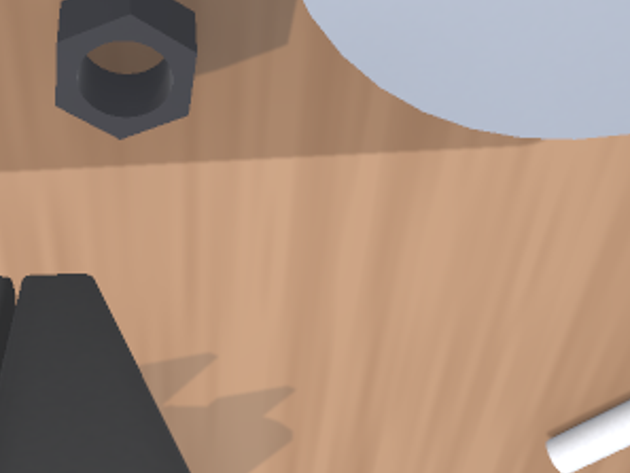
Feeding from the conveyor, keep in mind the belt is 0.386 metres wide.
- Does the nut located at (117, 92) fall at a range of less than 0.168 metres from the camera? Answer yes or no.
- yes
